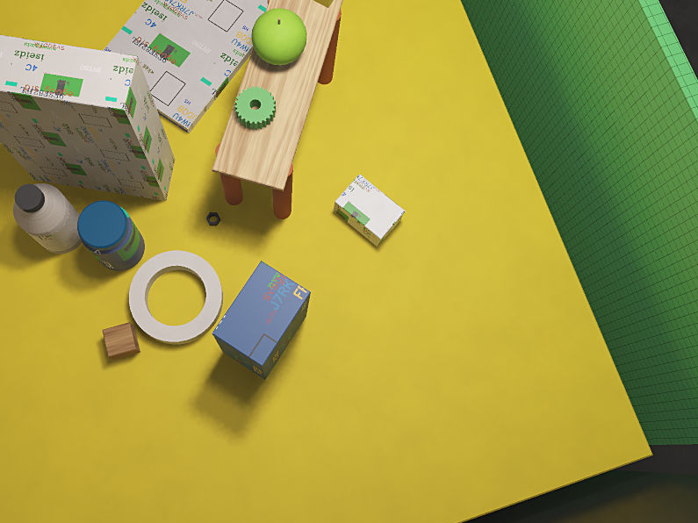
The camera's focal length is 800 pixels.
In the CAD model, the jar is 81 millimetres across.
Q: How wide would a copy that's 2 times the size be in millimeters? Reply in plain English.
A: It works out to 162 millimetres.
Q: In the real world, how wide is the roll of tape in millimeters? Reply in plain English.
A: 151 millimetres
